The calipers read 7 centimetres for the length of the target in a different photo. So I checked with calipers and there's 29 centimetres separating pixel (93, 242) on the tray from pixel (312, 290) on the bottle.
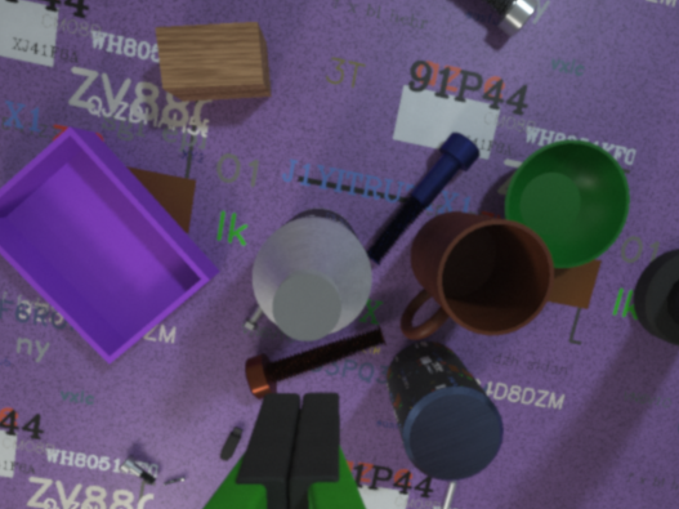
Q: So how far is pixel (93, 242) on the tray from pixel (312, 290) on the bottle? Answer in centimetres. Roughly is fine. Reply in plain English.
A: The 3D distance between pixel (93, 242) on the tray and pixel (312, 290) on the bottle comes to 29 centimetres.
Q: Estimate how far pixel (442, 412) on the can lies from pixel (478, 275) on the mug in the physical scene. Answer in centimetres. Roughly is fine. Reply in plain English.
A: Pixel (478, 275) on the mug and pixel (442, 412) on the can are 14 centimetres apart.
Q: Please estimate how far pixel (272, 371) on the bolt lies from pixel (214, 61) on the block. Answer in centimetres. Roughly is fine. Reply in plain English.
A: The straight-line distance between pixel (272, 371) on the bolt and pixel (214, 61) on the block is 25 centimetres.
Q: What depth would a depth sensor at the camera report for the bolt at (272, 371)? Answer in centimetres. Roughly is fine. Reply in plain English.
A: The depth of the bolt at (272, 371) is 41 centimetres.
